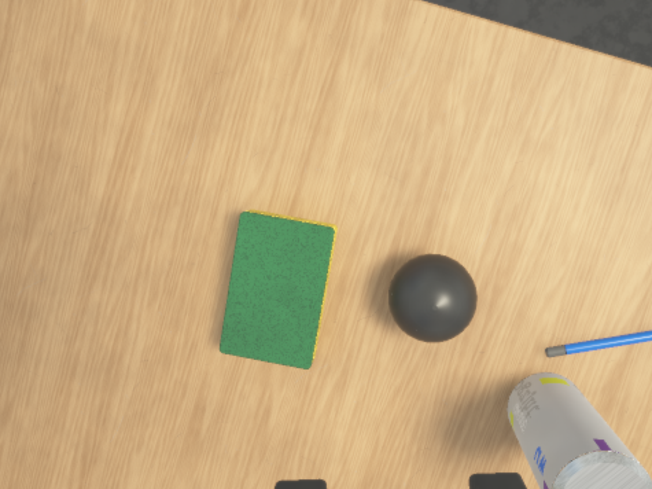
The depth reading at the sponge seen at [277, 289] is 433 mm.
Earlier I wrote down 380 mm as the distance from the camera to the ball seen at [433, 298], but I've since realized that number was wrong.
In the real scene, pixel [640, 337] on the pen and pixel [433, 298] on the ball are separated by 157 mm, point to point.
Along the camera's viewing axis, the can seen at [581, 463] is 319 mm out.
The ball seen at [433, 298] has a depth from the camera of 391 mm.
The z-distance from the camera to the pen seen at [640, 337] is 431 mm.
